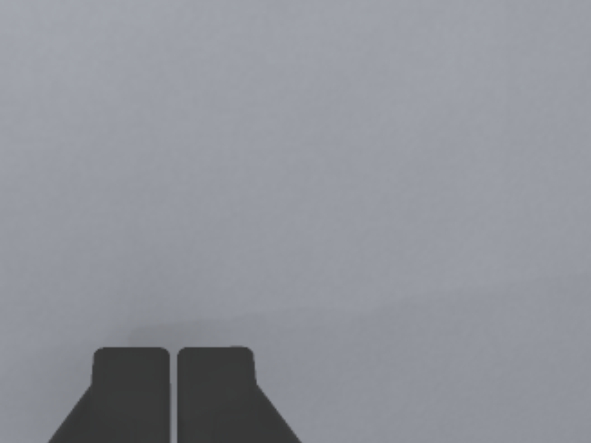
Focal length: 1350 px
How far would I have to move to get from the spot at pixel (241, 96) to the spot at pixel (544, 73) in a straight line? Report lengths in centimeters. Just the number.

3

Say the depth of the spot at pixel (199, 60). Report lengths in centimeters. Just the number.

11.5

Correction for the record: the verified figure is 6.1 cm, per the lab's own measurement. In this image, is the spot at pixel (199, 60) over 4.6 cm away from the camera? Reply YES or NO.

YES.

